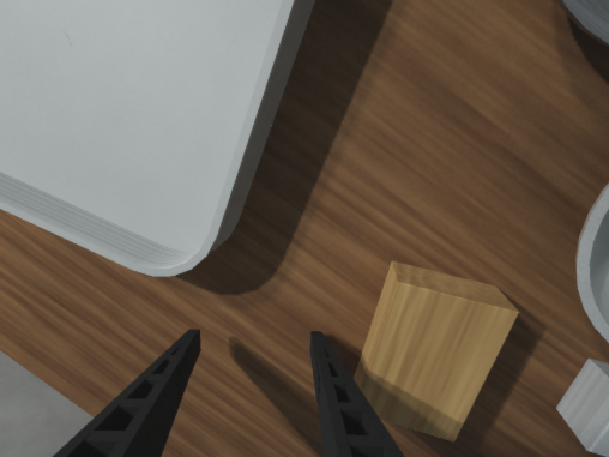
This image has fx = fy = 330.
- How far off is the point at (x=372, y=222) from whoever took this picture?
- 12.3 centimeters.
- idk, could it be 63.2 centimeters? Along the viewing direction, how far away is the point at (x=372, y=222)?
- The point at (x=372, y=222) sits about 12.3 centimeters away.
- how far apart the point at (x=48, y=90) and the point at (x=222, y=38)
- Around 7.3 centimeters, point to point.
